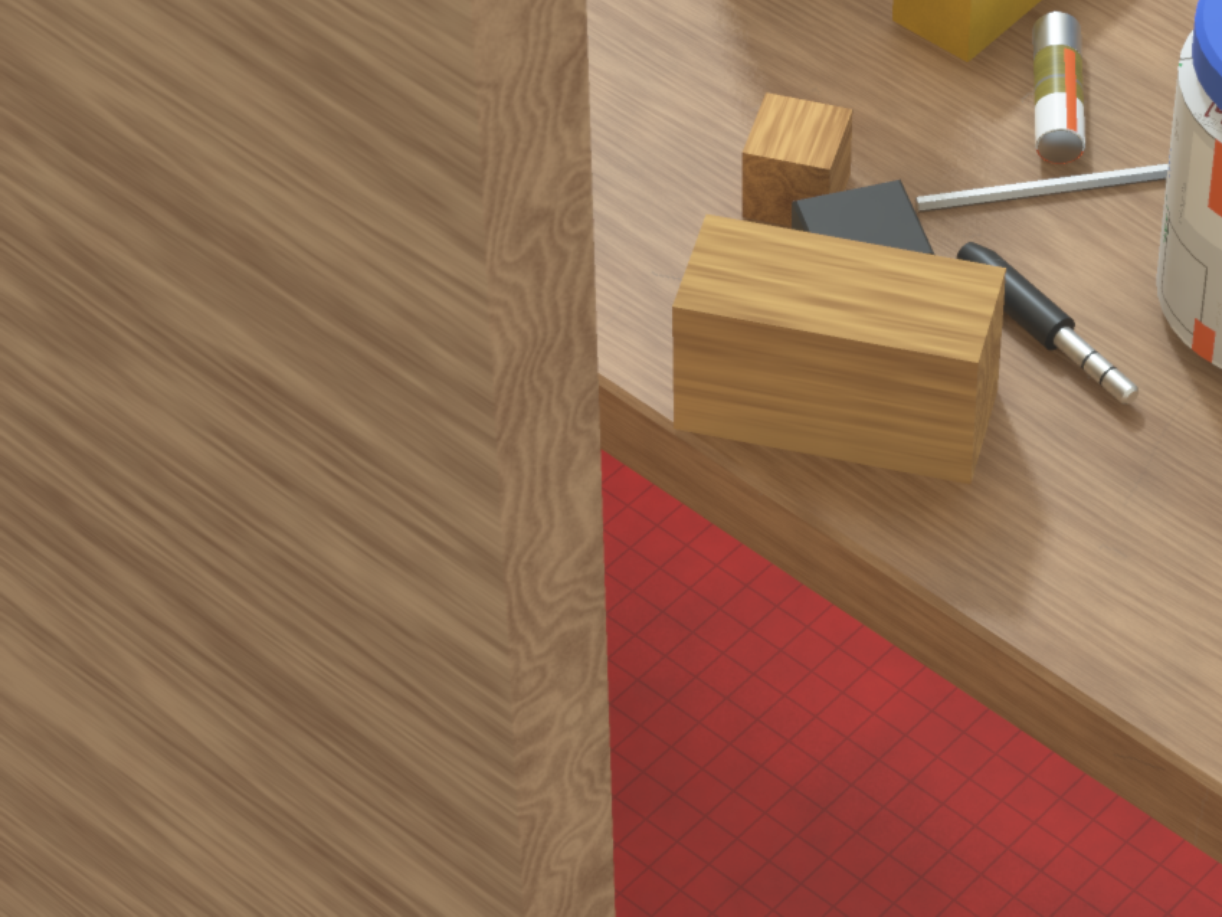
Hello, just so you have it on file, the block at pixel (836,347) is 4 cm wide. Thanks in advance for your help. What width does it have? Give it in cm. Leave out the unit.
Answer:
4
